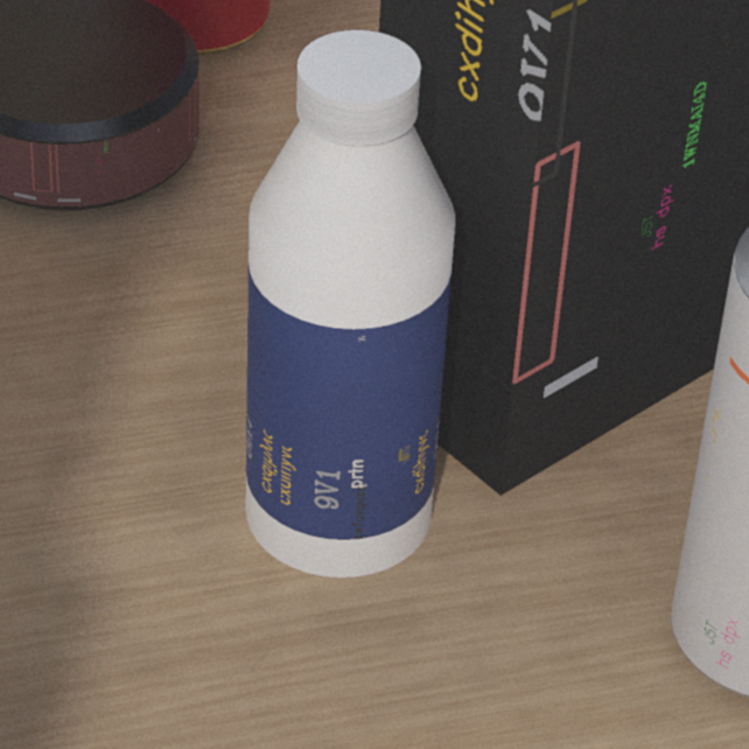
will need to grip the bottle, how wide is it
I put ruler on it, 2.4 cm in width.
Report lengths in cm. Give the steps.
Real span = 2.4 cm (as stated)
So the width is 2.4 cm.
